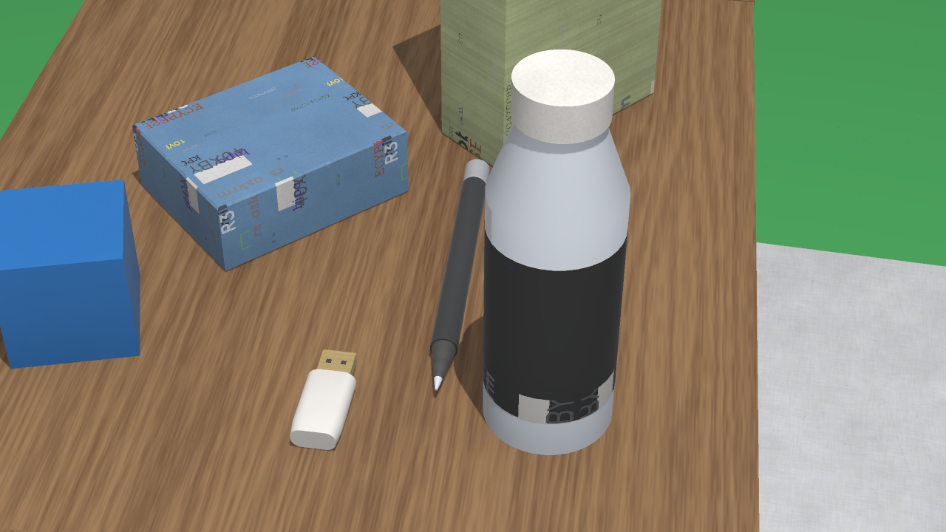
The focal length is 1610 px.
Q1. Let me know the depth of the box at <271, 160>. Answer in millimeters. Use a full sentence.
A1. The depth of the box at <271, 160> is 611 mm.

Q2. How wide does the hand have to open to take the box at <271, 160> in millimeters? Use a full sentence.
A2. Width-wise, the box at <271, 160> comes in at 93 mm.

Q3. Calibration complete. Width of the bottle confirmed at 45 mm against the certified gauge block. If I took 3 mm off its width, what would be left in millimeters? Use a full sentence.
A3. That comes to 42 mm.

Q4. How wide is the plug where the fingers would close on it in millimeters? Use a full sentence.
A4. The width of the plug is 17 mm.

